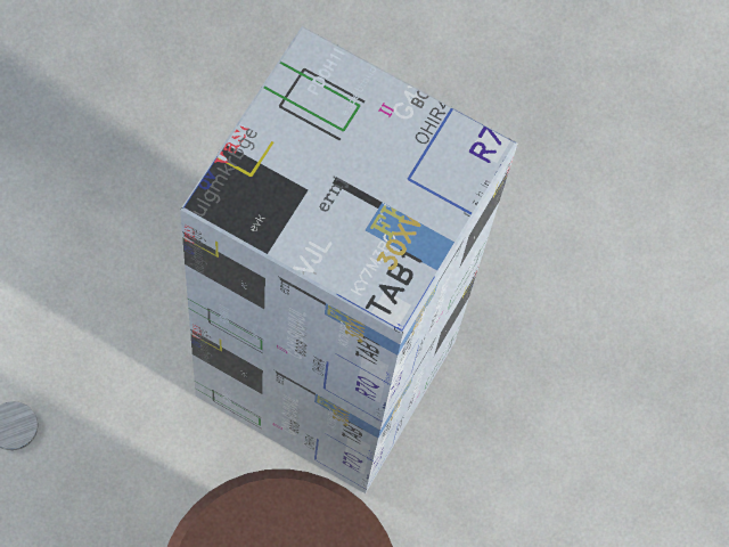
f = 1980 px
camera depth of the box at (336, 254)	55.9 centimetres
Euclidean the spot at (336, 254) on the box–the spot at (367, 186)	2.3 centimetres
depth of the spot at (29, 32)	78.4 centimetres
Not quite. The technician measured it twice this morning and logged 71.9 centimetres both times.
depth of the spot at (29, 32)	71.9 centimetres
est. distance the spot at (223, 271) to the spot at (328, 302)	3.9 centimetres
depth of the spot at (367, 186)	52 centimetres
